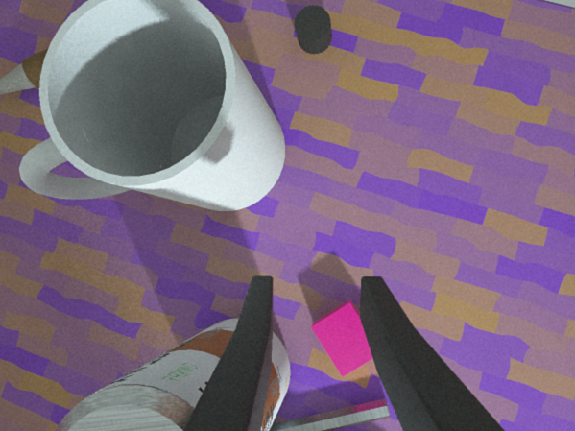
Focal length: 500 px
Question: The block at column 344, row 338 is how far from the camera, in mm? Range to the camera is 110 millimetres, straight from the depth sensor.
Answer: Along the camera's viewing axis, the block at column 344, row 338 is 110 millimetres out.

